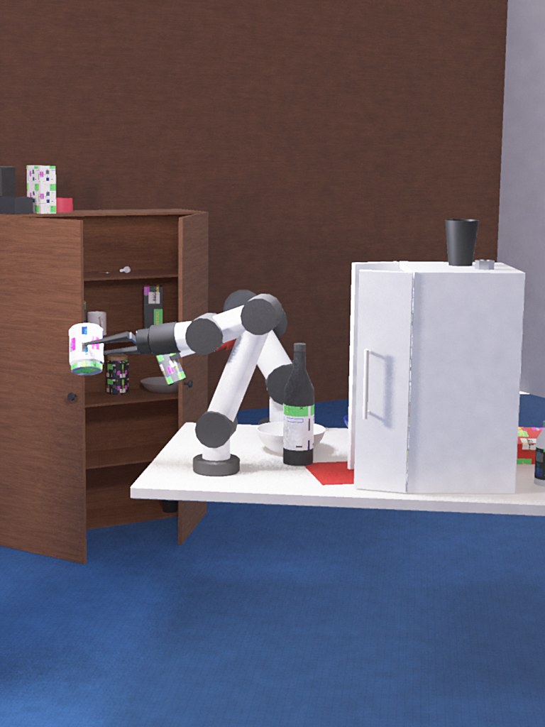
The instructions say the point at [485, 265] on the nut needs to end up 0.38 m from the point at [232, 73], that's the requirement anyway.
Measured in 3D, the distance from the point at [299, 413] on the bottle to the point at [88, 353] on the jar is 0.54 m.
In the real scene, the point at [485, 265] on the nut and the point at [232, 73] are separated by 4.05 m, point to point.
